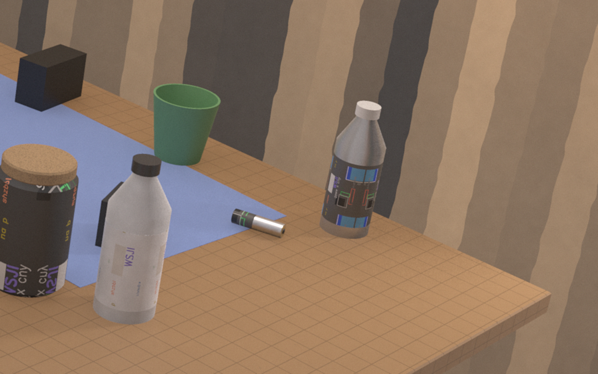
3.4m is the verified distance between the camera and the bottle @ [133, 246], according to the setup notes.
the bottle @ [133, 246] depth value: 3.4m.
